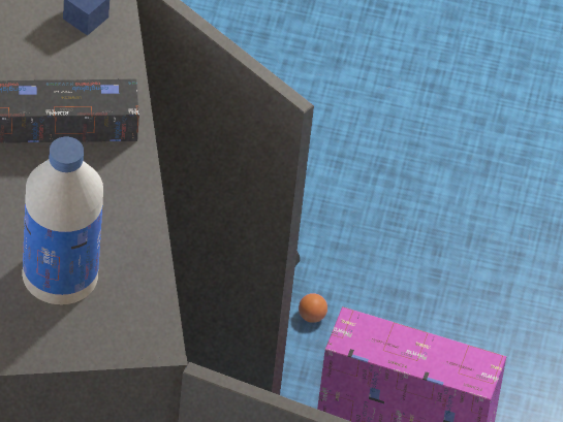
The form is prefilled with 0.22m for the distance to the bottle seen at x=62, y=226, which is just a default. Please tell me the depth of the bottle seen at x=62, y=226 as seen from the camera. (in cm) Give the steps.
True size ~ 6.7 cm
Edges: (25, 219), (100, 222)
Size in the image = sqrt((100 - 25)**2 + (222 - 219)**2) = 75 px
Focal length ~ 4530 px
Distance from the camera = focal length * true size / size in the image = 4530 * 6.7 / 75 = 404.7 cm
